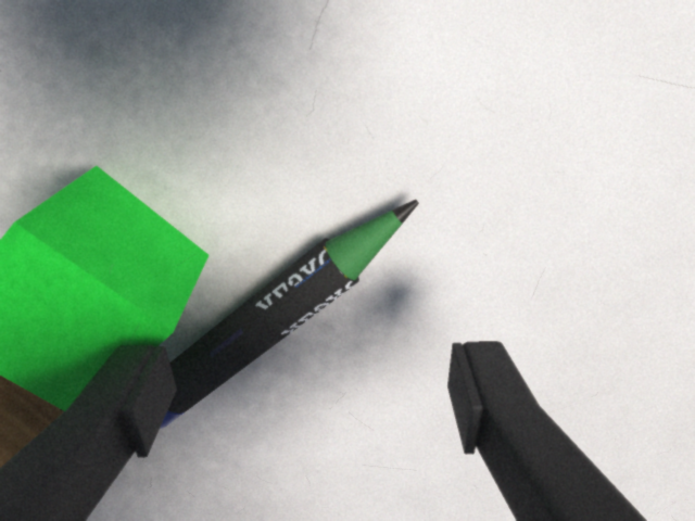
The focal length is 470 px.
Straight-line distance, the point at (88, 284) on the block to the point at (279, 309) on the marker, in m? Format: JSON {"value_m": 0.051}
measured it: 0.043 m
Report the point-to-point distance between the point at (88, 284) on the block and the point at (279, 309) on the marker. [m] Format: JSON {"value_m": 0.043}
